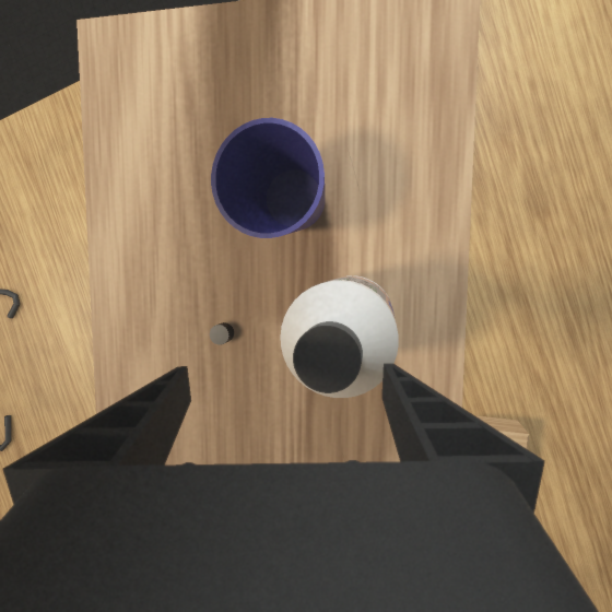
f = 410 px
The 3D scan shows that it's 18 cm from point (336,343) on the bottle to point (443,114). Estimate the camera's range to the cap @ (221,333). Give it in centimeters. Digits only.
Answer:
28
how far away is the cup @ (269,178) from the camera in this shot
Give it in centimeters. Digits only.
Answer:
26.5
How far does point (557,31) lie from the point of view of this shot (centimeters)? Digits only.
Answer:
23.6
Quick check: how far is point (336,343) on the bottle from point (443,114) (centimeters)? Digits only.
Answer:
18
